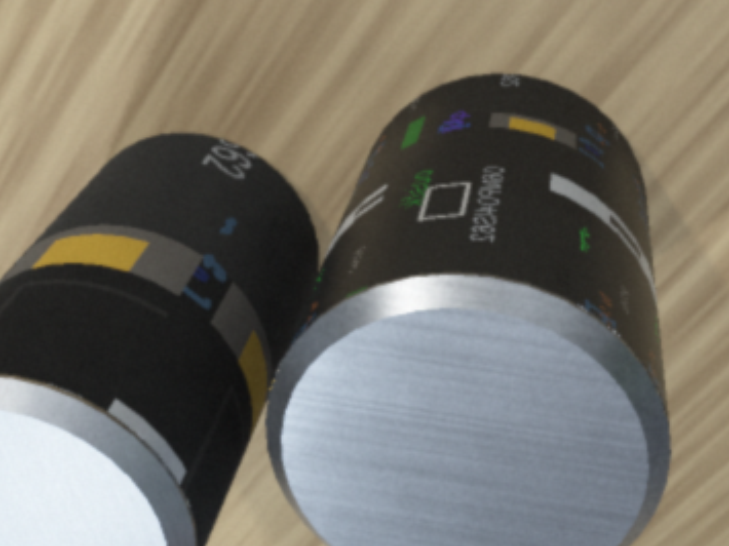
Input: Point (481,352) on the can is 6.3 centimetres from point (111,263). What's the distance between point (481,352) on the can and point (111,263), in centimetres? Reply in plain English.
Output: 6.3 centimetres
